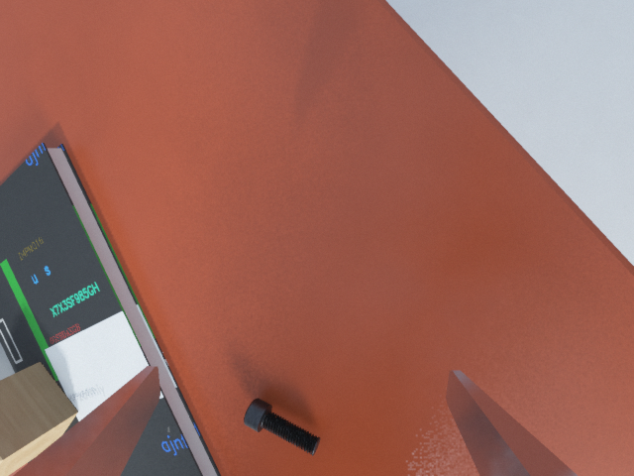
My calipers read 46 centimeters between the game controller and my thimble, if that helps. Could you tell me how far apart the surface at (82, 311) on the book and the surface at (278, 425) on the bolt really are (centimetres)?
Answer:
12.4 cm
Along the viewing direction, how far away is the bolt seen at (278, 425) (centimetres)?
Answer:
15.8 cm
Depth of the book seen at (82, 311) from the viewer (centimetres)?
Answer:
19.5 cm
